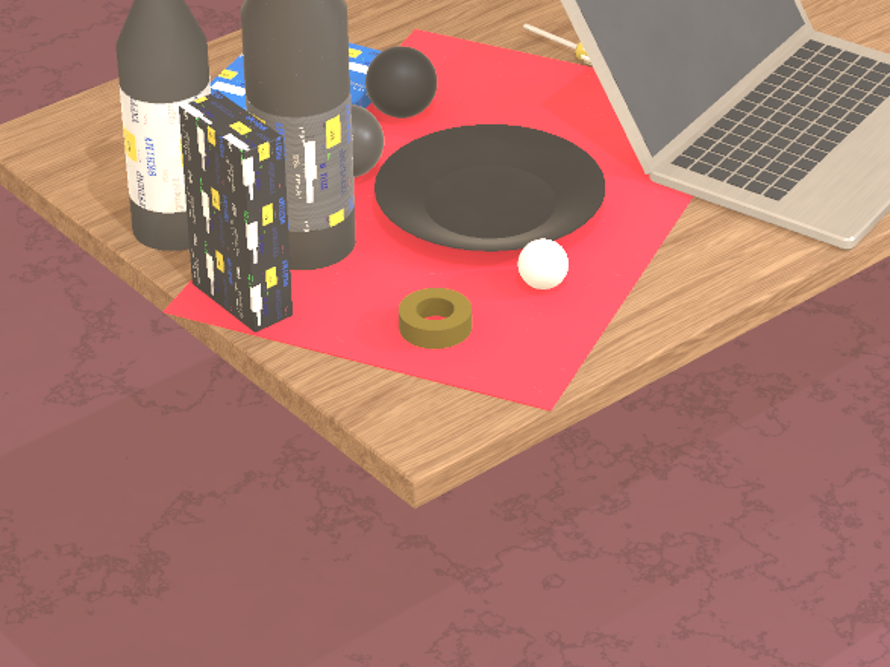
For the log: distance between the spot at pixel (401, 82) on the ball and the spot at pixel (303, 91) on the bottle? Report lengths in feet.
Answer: 0.9 feet
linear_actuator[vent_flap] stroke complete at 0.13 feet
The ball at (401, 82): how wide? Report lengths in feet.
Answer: 0.2 feet
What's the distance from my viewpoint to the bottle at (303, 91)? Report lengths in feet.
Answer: 7.8 feet
